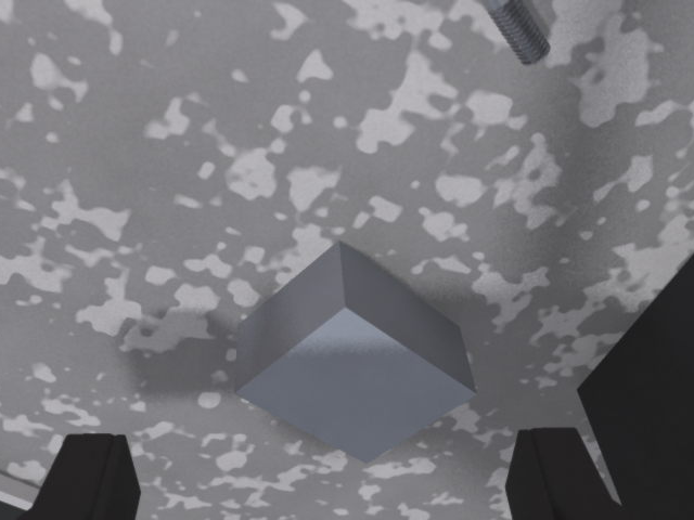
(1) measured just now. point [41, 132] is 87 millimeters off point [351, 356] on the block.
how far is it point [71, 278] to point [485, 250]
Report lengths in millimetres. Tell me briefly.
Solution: I get 107 millimeters.
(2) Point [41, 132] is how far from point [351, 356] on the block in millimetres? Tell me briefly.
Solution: It's 87 millimeters, as stated.
